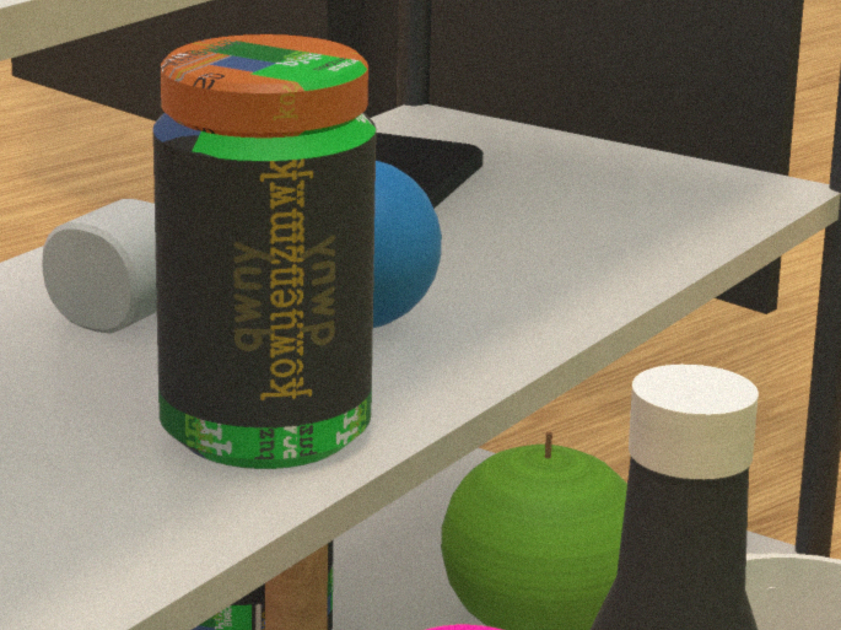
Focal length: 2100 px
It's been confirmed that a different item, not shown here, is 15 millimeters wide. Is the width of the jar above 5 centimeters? yes
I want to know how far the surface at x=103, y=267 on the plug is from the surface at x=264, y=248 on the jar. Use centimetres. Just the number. 12.6
